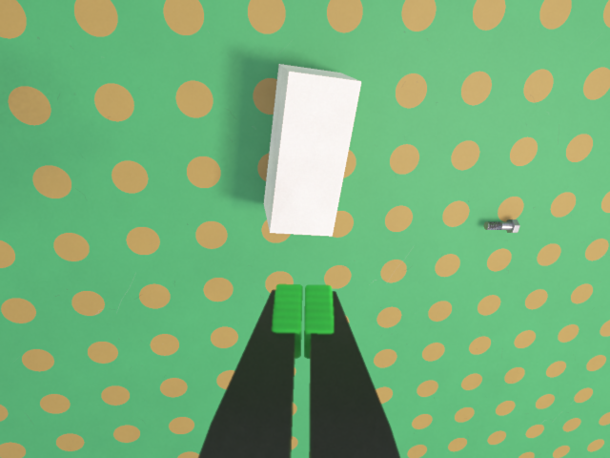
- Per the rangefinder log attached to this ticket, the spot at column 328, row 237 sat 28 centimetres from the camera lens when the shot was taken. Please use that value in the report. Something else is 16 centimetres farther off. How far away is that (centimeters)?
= 44
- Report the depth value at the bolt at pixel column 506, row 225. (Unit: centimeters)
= 29.2
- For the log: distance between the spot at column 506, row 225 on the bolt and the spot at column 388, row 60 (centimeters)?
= 14.4
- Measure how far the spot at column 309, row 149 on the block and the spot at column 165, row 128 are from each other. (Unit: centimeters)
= 8.5
